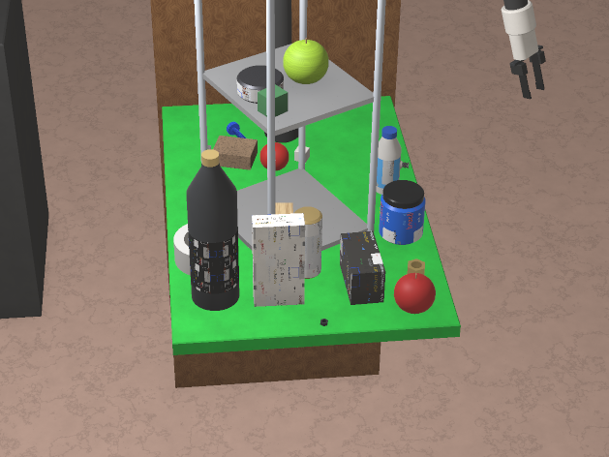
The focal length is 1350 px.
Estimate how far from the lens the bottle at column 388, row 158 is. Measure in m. About 2.69m.
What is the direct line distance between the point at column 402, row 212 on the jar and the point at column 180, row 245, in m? About 0.42m.
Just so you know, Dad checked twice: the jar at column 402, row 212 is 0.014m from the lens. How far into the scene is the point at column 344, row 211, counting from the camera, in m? About 2.68m.
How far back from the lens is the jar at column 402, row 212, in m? It looks closer to 2.56m, so I'd double-check that 0.014m.
